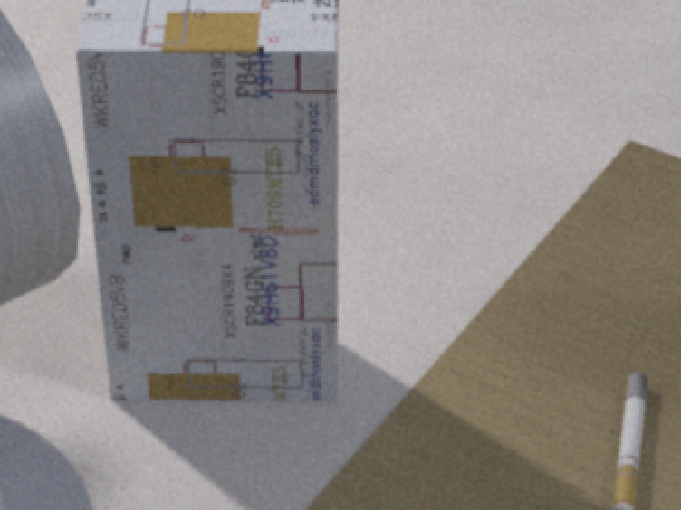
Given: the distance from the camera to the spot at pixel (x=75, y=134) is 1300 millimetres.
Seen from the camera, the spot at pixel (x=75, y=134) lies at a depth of 1300 millimetres.
